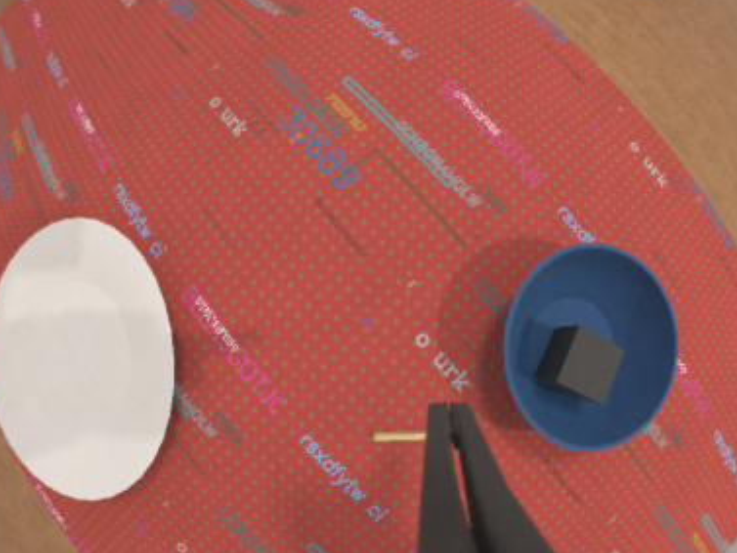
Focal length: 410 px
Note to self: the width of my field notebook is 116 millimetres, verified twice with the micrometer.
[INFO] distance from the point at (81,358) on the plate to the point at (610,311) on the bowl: 364 millimetres.
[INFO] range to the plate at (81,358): 240 millimetres.
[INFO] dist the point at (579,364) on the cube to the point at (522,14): 283 millimetres.
